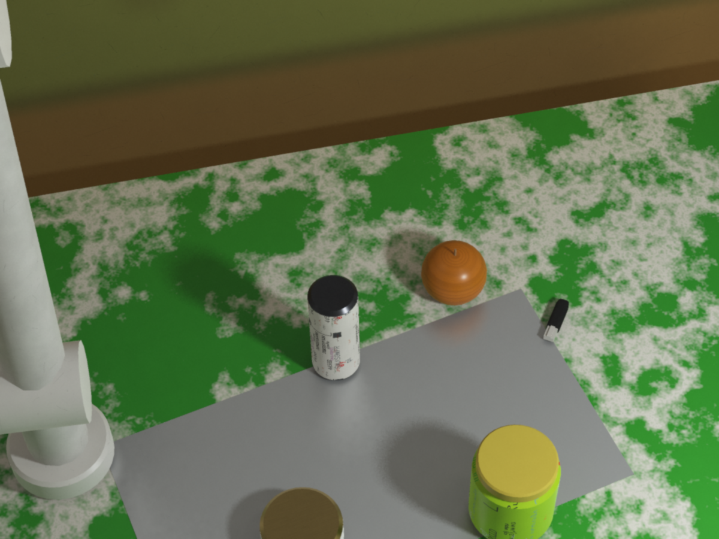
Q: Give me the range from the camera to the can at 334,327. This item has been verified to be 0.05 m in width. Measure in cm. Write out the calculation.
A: Actual span ≈ 5.0 cm (as stated)
Opposite edges: (309, 328), (358, 326)
Apparent span = √((358 - 309)² + (328 - 326)²) = 49 px
Focal length ≈ 1560 px
Distance from the camera = focal length × actual span / apparent span = 1560 × 5.0 / 49 = 159.2 cm
